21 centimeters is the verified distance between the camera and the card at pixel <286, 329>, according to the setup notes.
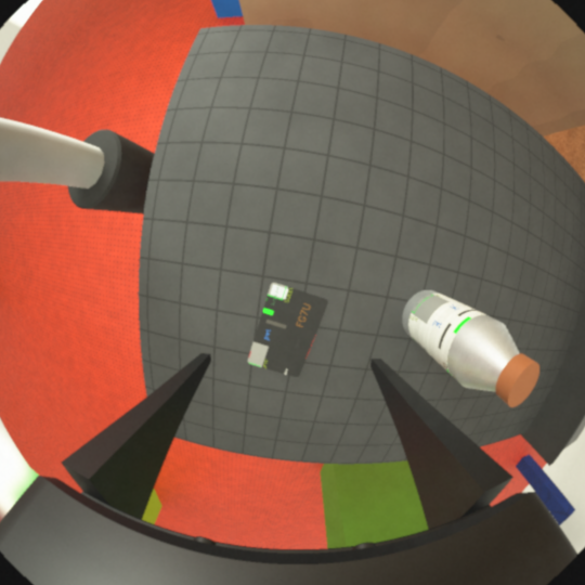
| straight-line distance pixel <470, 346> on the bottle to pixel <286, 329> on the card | 14.6 centimeters |
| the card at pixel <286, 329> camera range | 21 centimeters |
